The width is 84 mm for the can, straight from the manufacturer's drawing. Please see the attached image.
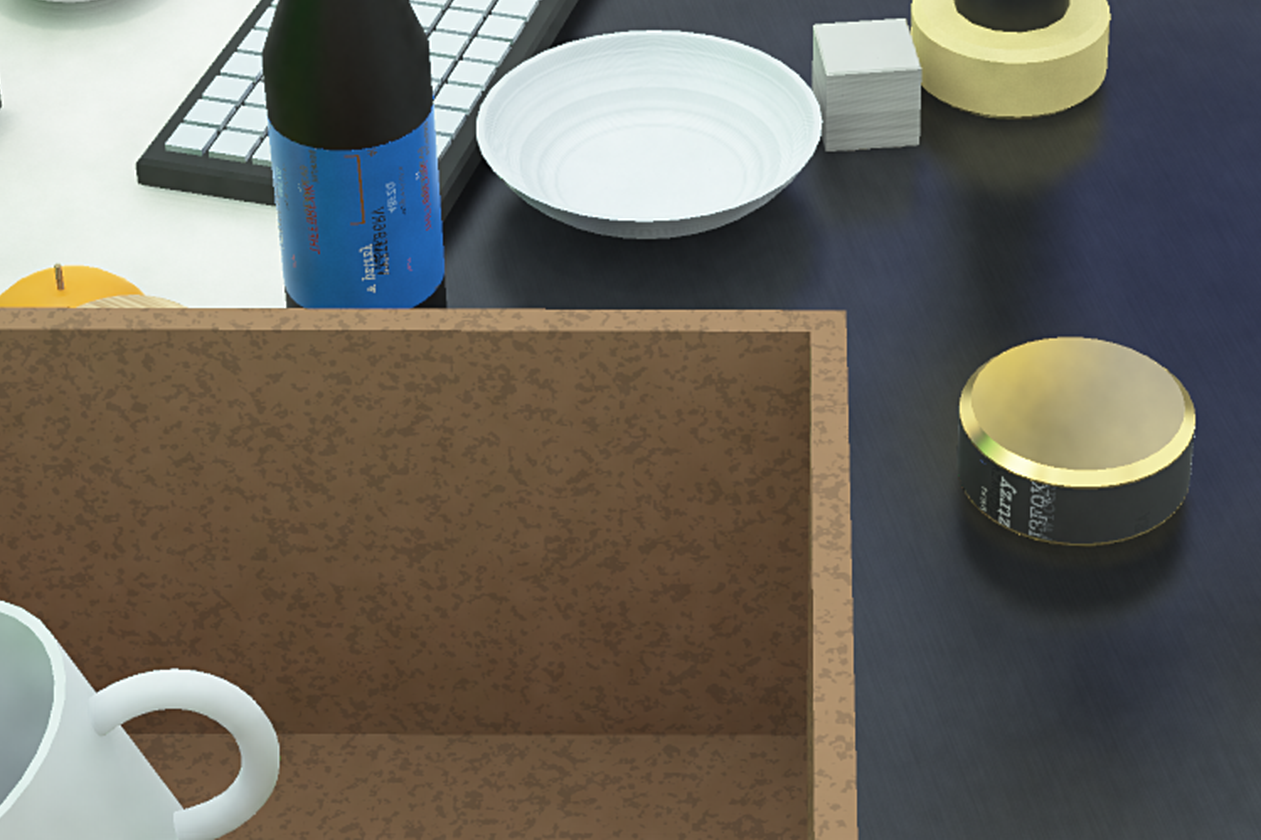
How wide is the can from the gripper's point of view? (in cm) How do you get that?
Actual size ~ 8.4 cm (given)
No estimate is needed, so the answer is 8.4 cm.
